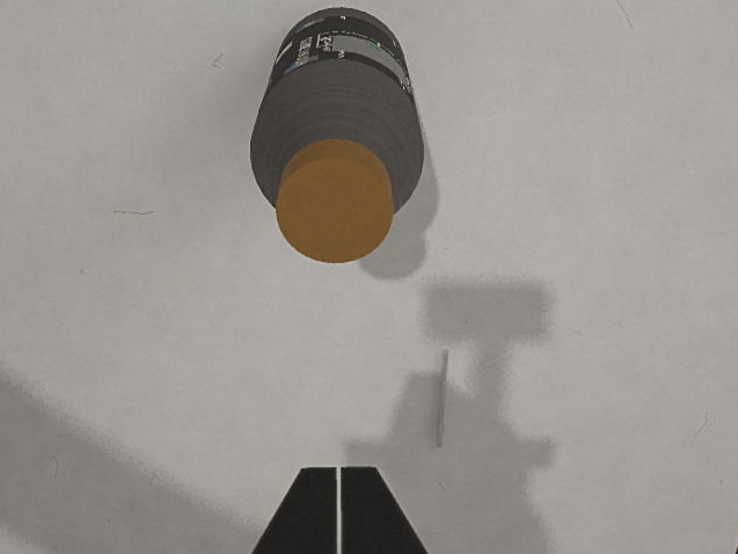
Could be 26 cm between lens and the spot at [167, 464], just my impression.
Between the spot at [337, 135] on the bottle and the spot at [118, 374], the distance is 23 cm.
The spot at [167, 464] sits 40 cm from the camera.
